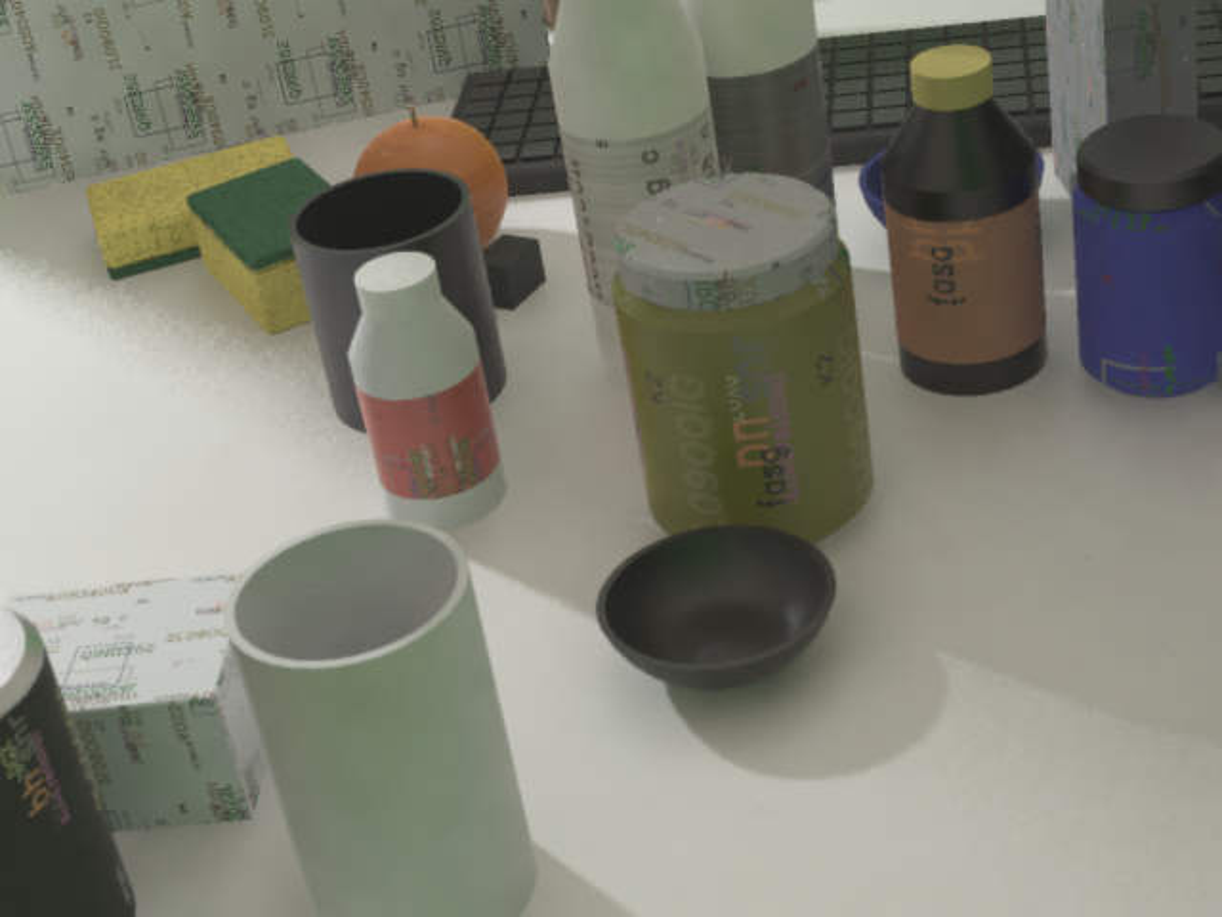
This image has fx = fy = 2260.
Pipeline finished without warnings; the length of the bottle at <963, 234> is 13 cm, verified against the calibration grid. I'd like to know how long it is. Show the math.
True size ~ 13.0 cm (from the question)
There's nothing to calculate: the length is 13.0 cm.
